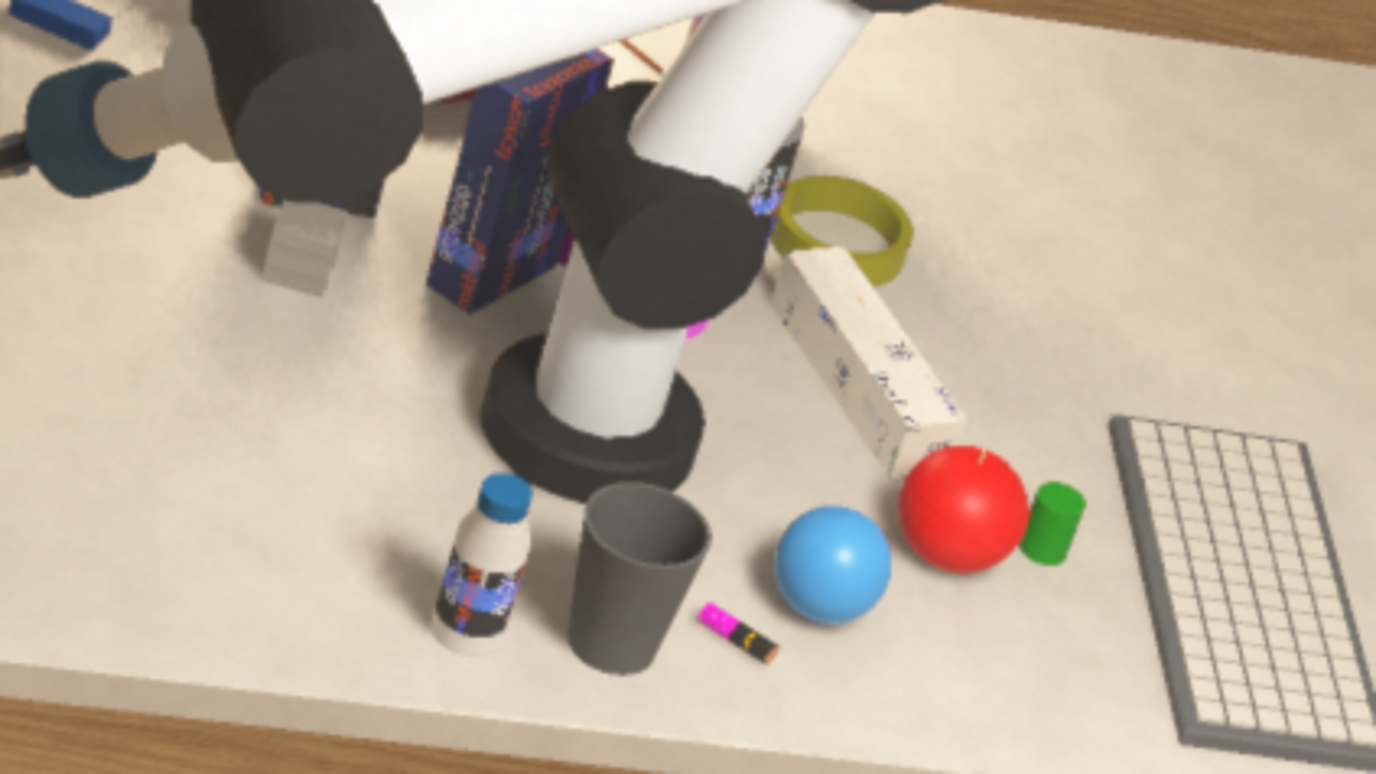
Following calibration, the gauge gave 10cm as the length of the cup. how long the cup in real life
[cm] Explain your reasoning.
Physical span = 10.0 cm (your figure)
So the length is 10.0 cm.
